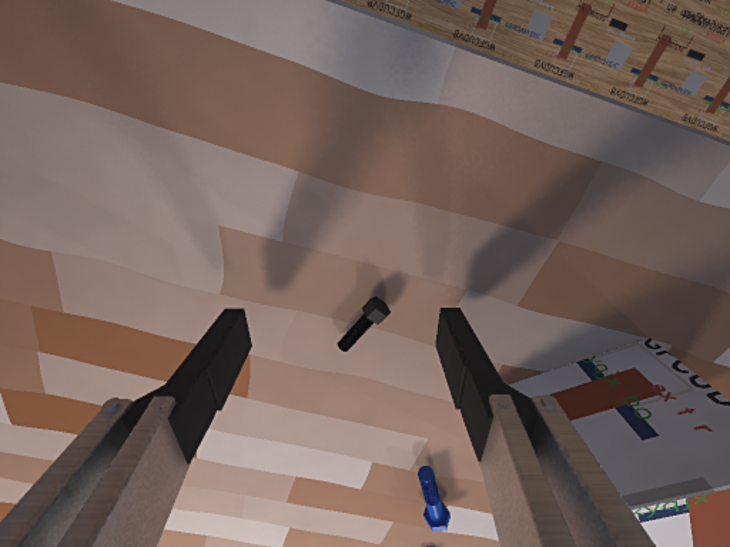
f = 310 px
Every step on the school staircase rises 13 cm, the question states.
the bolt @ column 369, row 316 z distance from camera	16.1 cm.
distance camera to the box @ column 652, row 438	14 cm.
